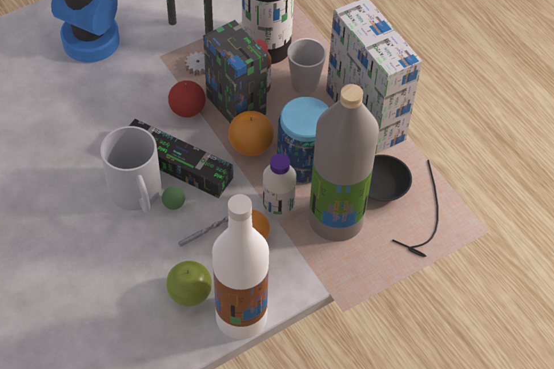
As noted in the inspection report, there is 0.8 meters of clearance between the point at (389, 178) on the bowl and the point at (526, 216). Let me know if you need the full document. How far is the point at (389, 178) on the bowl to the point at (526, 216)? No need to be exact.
0.8 meters
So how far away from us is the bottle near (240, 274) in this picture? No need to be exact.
The depth is 1.3 meters.
